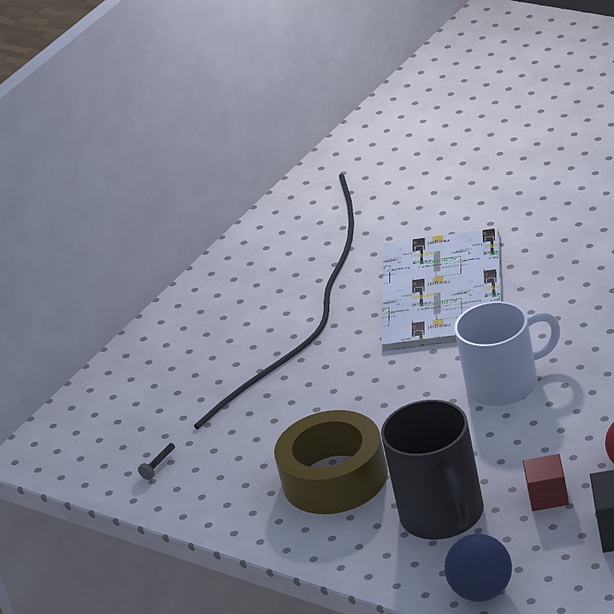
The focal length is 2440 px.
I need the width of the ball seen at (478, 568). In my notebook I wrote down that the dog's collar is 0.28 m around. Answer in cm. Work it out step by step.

Distance ≈ 239.0 cm
Edge pixels: (454, 591), (501, 544)
Apparent size = √((501 - 454)² + (591 - 544)²) = 66 px
Physical size = distance × apparent size / focal length = 239.0 × 66 / 2440 = 6.5 cm
